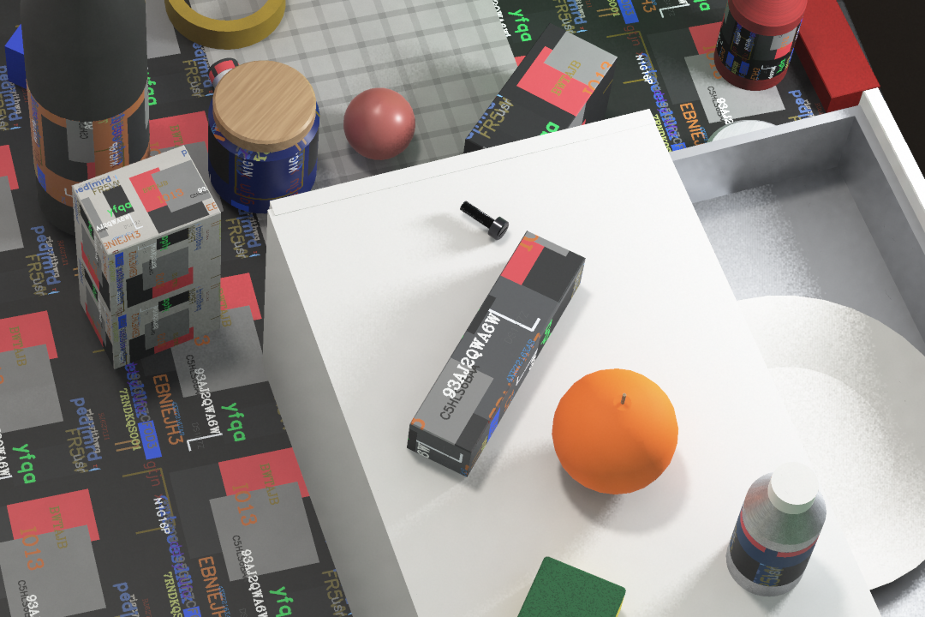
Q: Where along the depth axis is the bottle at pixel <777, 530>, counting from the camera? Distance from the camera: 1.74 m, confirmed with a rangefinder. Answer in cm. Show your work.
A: Depth = 174.0 cm (your figure)
So the depth is 174.0 cm.
